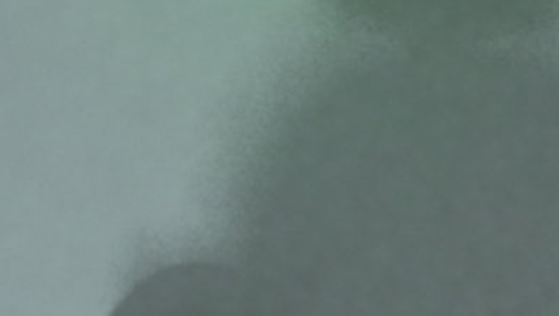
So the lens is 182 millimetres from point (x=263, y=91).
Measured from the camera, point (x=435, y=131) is 169 millimetres away.
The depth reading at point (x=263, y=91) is 182 millimetres.
